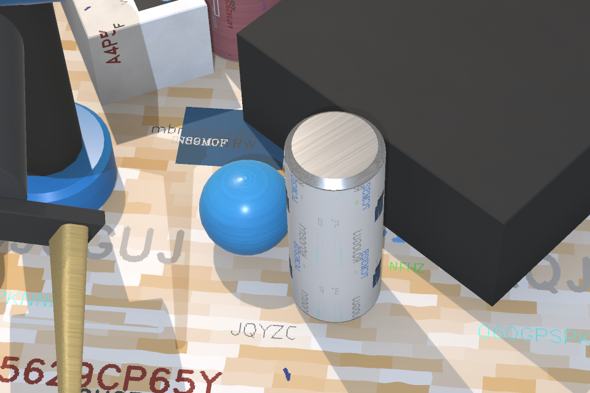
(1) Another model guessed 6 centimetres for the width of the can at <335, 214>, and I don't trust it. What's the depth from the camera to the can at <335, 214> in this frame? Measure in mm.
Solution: About 762 millimeters.
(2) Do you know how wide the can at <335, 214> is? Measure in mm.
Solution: Something like 52 millimeters.
